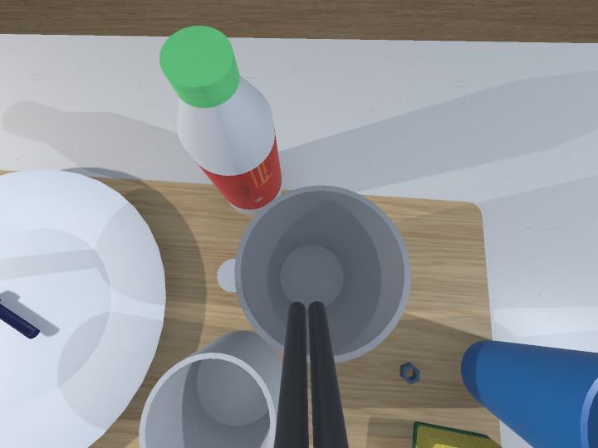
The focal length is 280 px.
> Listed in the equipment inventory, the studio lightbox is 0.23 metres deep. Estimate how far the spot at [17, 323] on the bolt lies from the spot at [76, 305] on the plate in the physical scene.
About 0.04 metres
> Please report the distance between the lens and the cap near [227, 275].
About 0.215 metres
